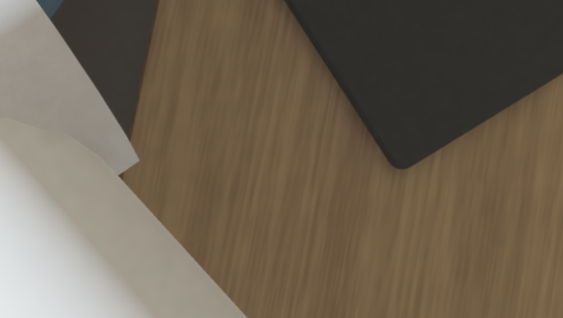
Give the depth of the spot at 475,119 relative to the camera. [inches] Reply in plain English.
It's 38 inches away.
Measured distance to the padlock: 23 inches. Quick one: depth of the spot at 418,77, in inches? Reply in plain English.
Roughly 38.1 inches from the viewpoint.
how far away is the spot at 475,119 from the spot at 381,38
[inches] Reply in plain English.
3 inches or so.
